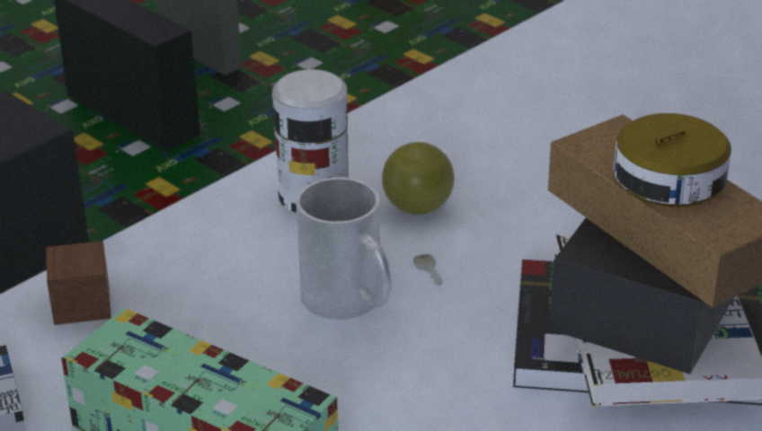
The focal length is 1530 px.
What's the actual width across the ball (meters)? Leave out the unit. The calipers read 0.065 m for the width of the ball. 0.065
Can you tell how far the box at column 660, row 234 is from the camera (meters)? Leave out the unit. 1.131
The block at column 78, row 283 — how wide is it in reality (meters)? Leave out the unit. 0.049
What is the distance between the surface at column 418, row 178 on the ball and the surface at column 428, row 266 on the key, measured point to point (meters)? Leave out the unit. 0.083
